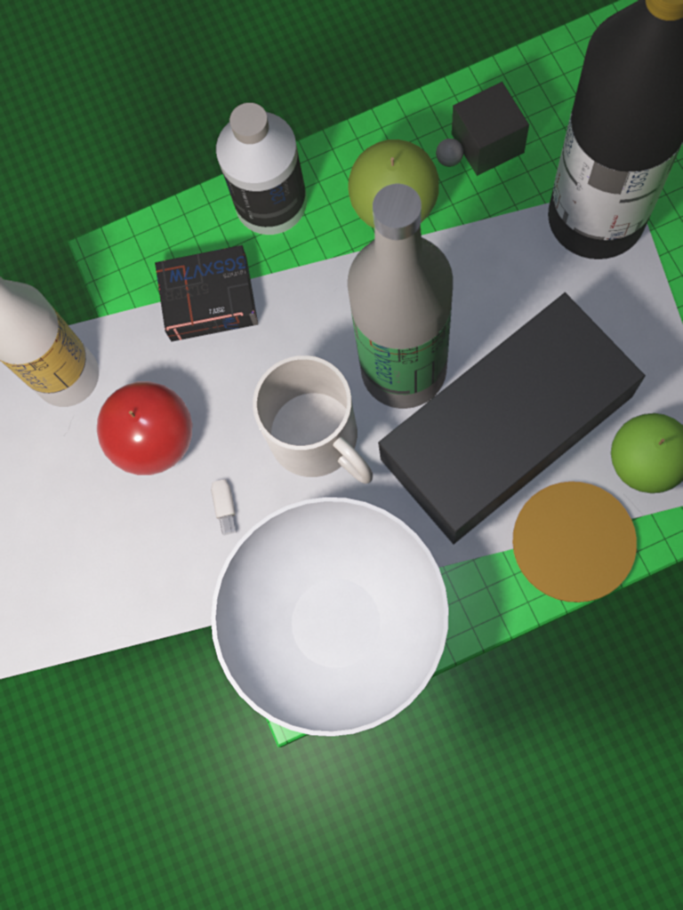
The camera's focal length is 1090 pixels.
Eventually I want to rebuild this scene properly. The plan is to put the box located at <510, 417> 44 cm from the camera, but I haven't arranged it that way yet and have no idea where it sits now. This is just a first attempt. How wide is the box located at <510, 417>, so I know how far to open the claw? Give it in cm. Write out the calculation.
Depth ≈ 89.3 cm
Opposite edges: (471, 367), (551, 464)
Size in the image = √((551 − 471)² + (464 − 367)²) = 126 px
True size = depth × size in the image / focal length = 89.3 × 126 / 1090 = 10.3 cm
